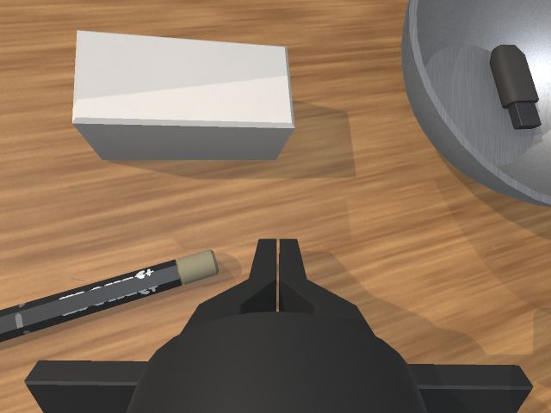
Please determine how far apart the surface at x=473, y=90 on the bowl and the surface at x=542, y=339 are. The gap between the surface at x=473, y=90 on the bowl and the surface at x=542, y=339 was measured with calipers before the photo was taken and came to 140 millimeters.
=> The answer is 140 millimeters.
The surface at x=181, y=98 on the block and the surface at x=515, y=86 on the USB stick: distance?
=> Straight line: 182 millimeters.
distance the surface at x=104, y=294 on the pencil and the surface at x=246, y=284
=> It comes to 56 millimeters.
